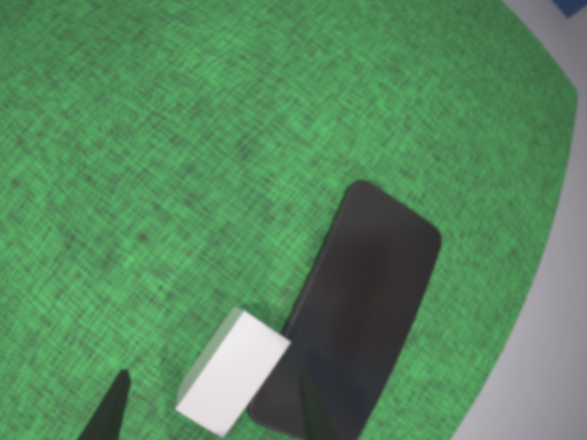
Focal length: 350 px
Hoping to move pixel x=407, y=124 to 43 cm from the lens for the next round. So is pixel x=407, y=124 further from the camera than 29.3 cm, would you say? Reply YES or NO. NO.
